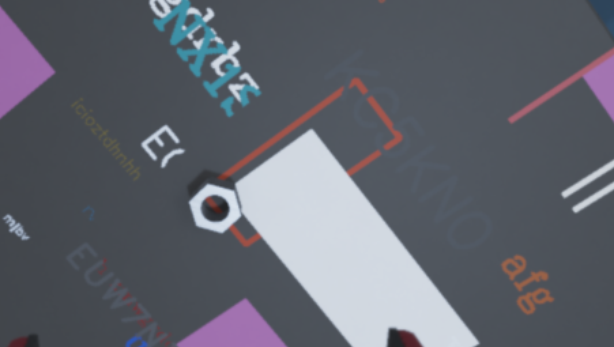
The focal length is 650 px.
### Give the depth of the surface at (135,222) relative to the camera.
around 14.7 inches

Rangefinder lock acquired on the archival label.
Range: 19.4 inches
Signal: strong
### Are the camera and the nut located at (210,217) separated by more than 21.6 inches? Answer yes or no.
no

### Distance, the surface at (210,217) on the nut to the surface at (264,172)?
around 1.6 inches

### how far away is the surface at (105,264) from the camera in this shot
around 15 inches

